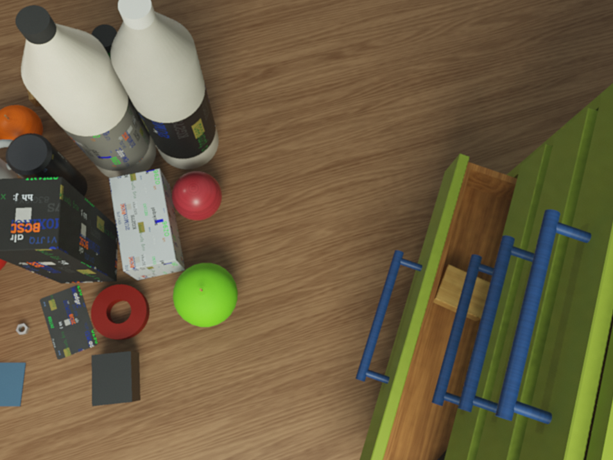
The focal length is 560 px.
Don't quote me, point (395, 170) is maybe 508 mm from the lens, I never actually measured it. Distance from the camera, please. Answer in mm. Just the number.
819
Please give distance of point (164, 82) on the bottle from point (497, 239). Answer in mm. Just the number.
435
